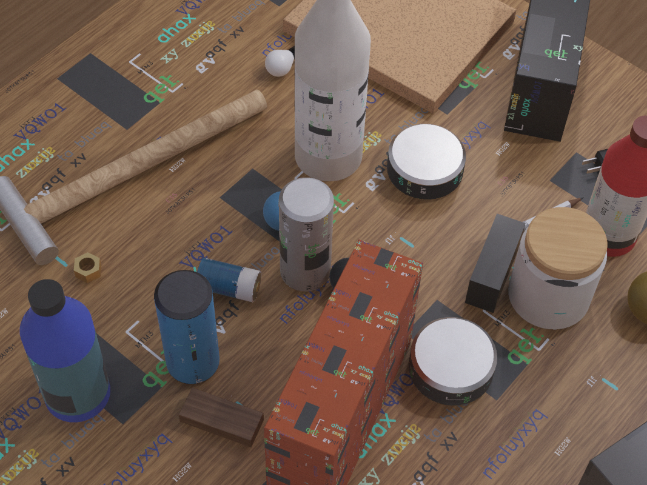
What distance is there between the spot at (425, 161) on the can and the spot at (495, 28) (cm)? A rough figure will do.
23
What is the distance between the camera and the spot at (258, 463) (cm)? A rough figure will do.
117
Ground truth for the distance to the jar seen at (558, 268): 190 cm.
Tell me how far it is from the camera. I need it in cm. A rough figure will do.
190
